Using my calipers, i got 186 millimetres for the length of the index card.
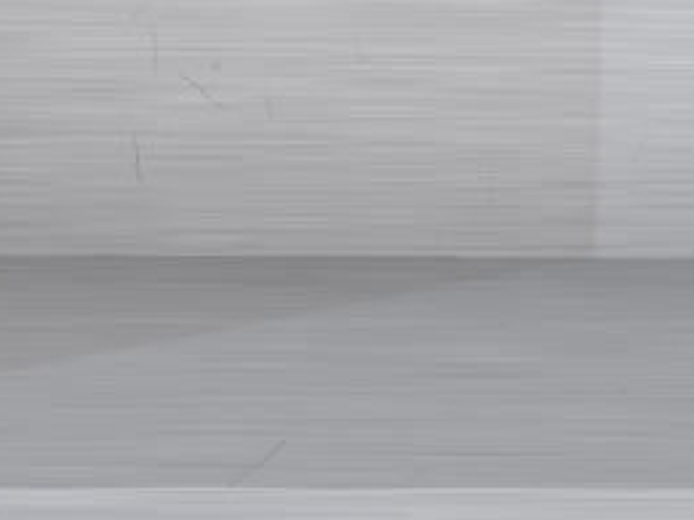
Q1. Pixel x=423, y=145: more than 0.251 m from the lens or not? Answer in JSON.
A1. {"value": false}

